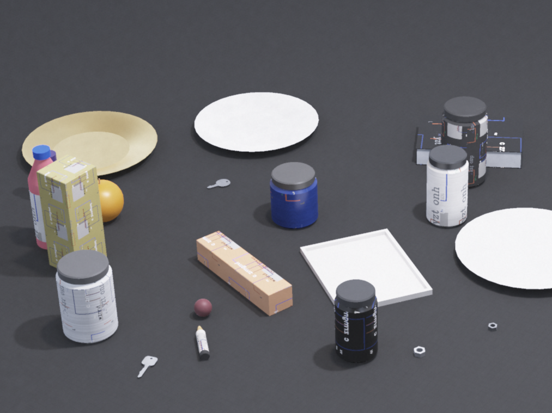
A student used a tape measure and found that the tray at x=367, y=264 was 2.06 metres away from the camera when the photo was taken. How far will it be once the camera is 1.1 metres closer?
0.96 metres
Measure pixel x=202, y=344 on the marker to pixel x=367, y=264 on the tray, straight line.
around 0.28 metres
